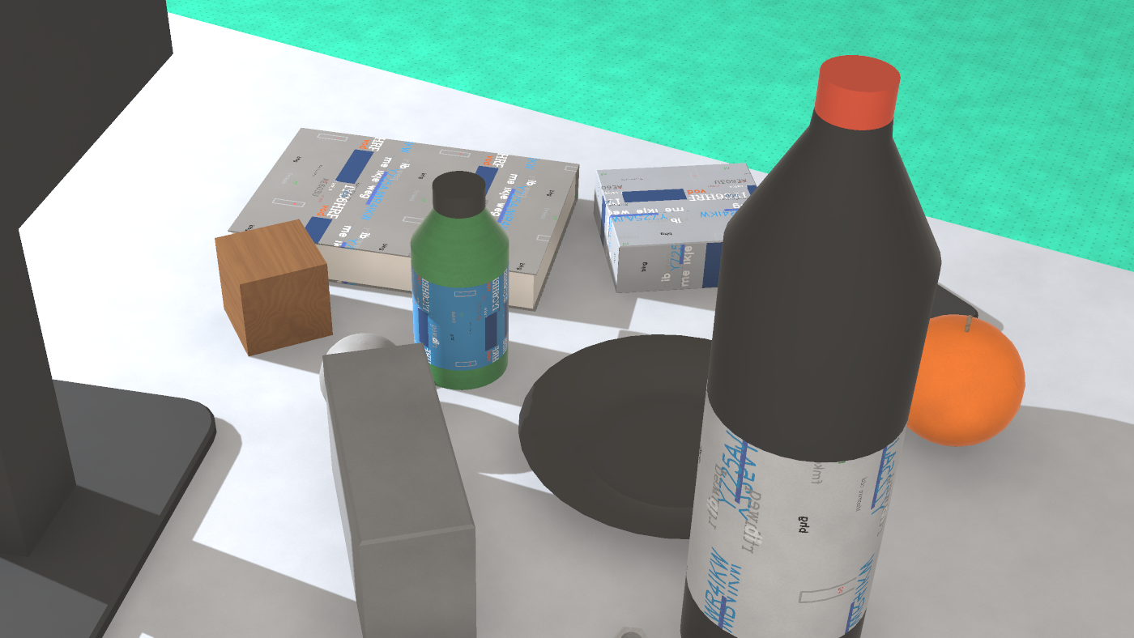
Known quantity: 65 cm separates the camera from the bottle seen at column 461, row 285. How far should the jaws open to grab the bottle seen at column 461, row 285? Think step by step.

Distance from the camera = 65.0 cm (as stated)
Endpoints: (411, 280), (508, 280)
Apparent size = 508 - 411 = 97 px
Focal length: about 1490 px
Physical size = distance from the camera * apparent size / focal length = 65.0 * 97 / 1490 = 4.2 cm
